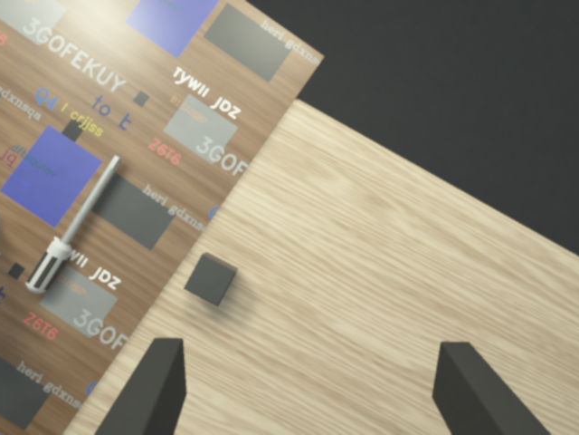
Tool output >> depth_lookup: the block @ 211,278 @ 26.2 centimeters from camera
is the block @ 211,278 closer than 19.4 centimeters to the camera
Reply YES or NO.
NO

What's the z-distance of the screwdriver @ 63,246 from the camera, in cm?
The camera is 26.7 centimeters from the screwdriver @ 63,246.

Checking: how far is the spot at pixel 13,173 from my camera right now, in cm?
The camera is 27.7 centimeters from the spot at pixel 13,173.

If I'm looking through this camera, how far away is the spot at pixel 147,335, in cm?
The camera is 28.4 centimeters from the spot at pixel 147,335.

